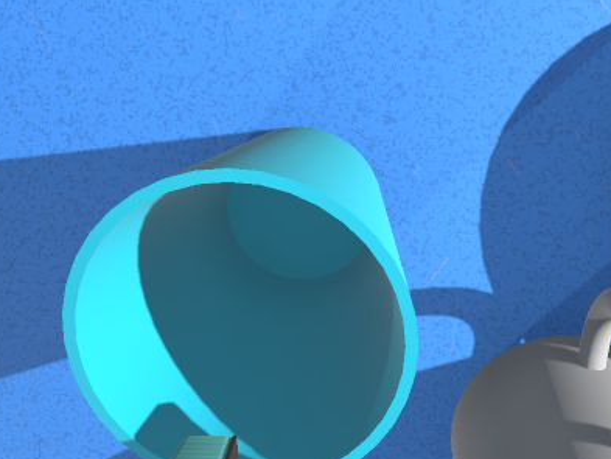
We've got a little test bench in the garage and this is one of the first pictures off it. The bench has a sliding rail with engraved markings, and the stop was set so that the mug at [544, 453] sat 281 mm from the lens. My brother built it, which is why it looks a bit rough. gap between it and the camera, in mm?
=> 281
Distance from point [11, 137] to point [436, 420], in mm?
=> 226
